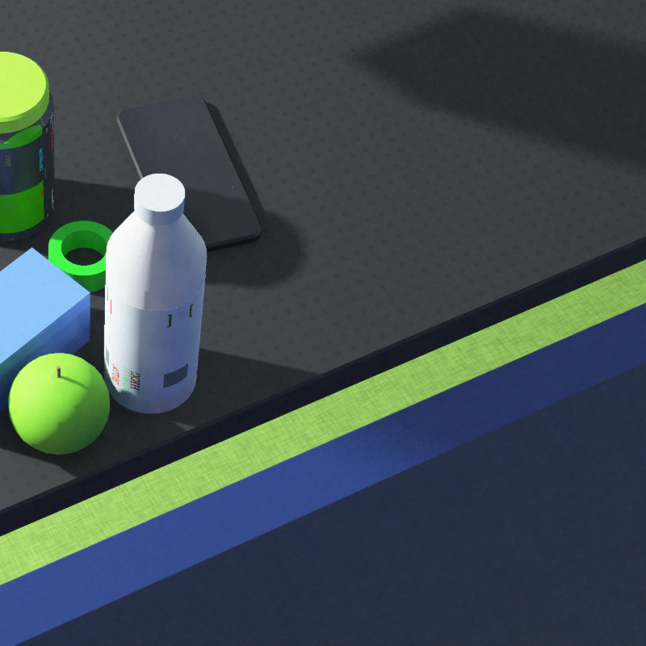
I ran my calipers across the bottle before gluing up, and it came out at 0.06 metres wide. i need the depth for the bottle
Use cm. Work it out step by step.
Real size = 6.0 cm (as stated)
Edges: (106, 292), (203, 294)
Size in pixels = sqrt((203 - 106)^2 + (294 - 292)^2) = 97 px
Focal length ≈ 1900 px
Depth = focal length * real size / size in pixels = 1900 * 6.0 / 97 = 117.5 cm
